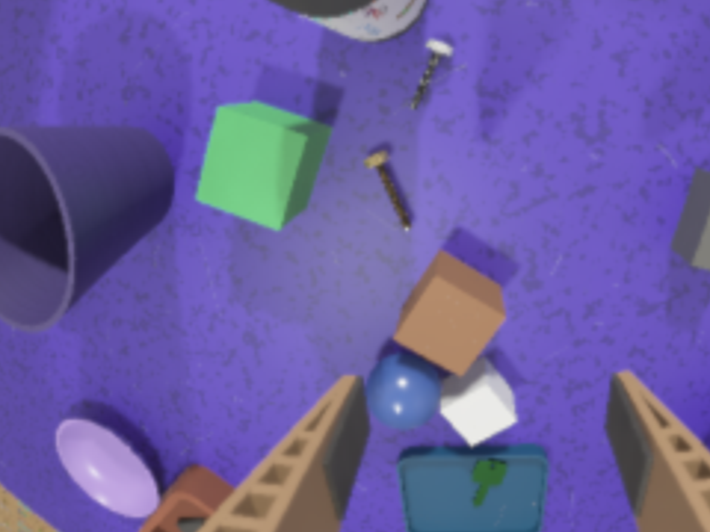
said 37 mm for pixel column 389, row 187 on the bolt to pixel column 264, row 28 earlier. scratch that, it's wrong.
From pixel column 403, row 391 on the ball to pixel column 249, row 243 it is 110 mm.
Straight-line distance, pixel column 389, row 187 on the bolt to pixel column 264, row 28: 101 mm.
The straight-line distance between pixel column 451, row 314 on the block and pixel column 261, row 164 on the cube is 103 mm.
